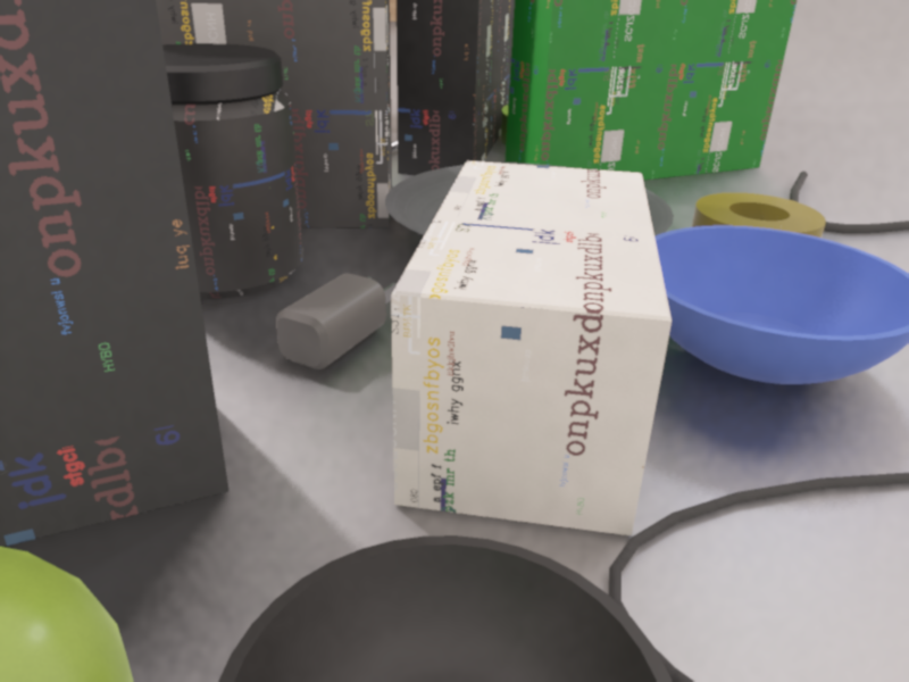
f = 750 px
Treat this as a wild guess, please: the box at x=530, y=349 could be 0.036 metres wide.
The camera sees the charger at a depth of 0.284 metres.
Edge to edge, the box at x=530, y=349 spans 0.069 metres.
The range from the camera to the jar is 0.313 metres.
